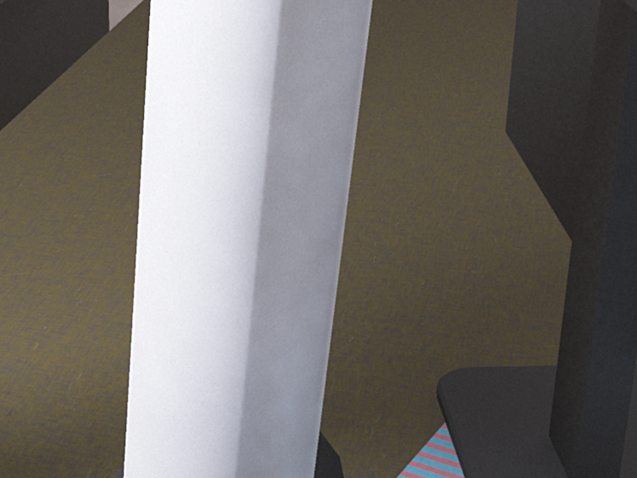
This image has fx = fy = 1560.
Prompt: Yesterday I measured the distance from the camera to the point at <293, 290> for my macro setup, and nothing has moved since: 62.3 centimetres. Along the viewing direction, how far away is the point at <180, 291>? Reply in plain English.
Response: The point at <180, 291> is at a depth of 62.3 centimetres.

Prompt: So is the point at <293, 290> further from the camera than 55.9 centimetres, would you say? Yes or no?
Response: Yes.

